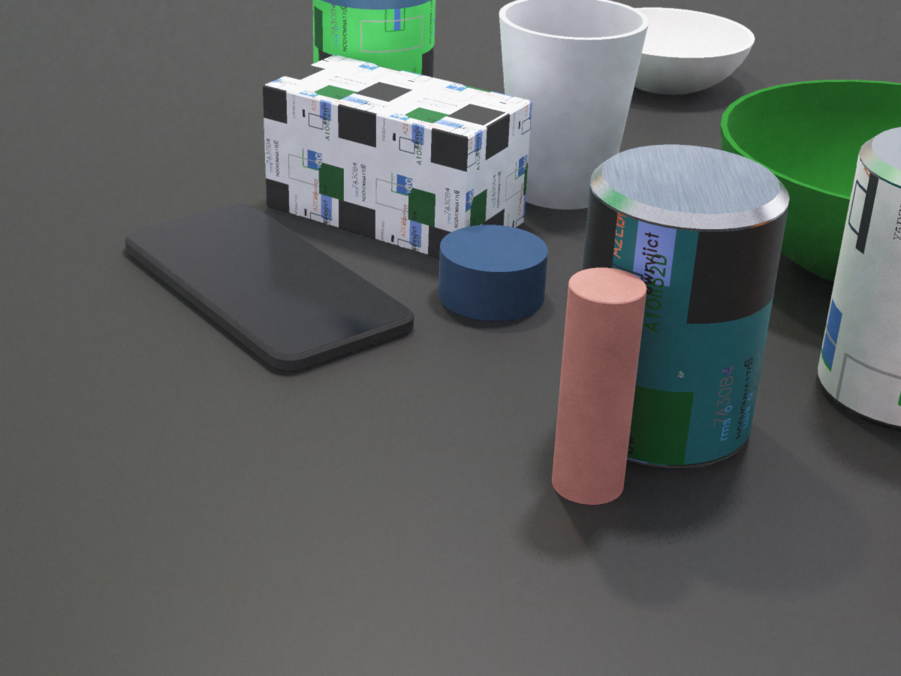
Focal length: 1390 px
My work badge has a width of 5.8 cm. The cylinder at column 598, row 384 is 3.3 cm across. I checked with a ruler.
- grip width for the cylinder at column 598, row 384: 3.3 cm
